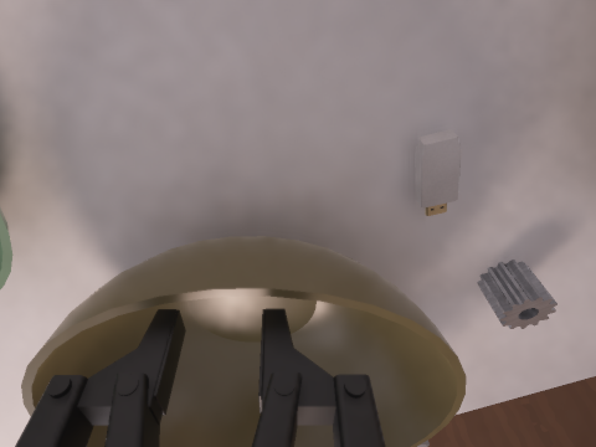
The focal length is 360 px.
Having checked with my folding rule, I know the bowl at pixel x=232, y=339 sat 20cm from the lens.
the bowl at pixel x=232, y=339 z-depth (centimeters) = 20
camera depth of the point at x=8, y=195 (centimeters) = 13.3
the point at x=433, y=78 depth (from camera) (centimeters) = 12
